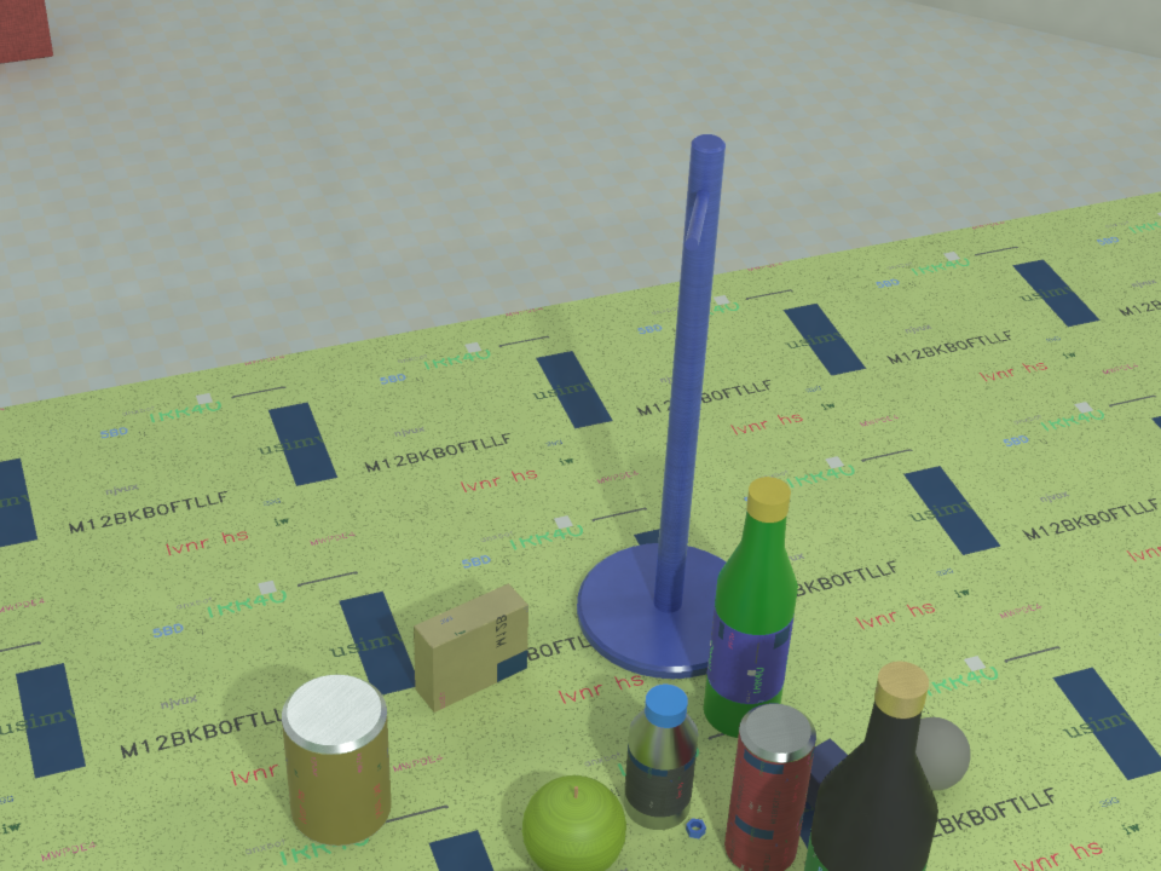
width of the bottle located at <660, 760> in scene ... 5 centimetres
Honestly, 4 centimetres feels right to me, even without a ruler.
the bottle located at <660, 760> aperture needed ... 5 centimetres
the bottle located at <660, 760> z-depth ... 137 centimetres
